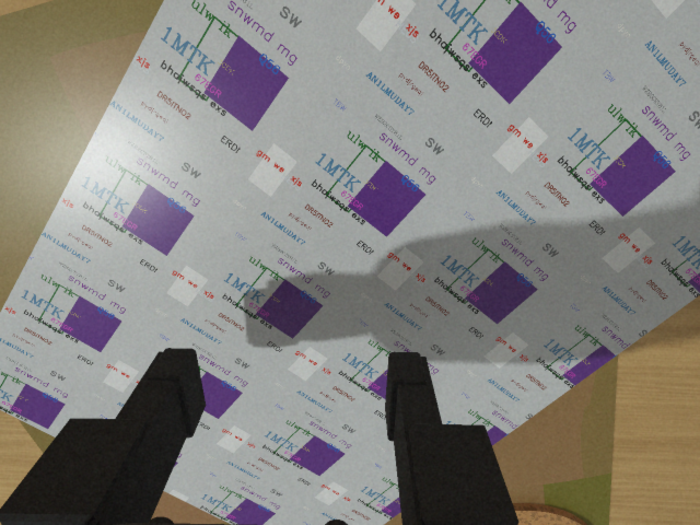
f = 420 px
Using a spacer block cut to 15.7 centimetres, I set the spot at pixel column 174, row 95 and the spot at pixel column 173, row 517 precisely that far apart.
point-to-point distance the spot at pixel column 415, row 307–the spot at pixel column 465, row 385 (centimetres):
3.3
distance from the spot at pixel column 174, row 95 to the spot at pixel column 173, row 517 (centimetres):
15.7
